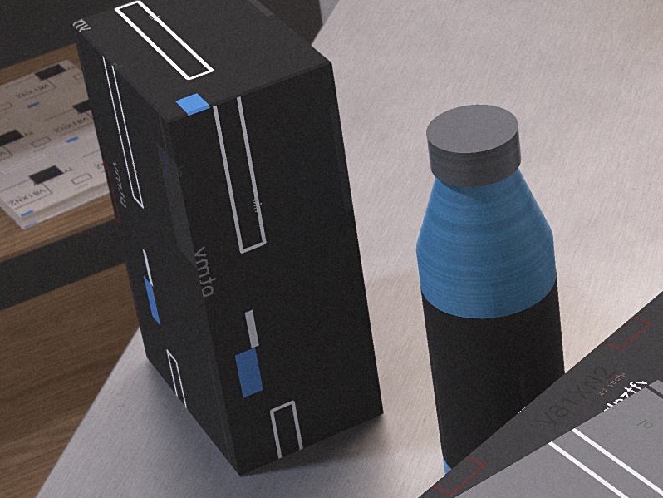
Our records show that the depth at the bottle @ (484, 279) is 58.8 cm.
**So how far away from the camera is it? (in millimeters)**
588 millimeters

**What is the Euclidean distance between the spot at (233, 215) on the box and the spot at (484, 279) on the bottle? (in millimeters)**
82 millimeters

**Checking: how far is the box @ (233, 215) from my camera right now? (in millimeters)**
621 millimeters

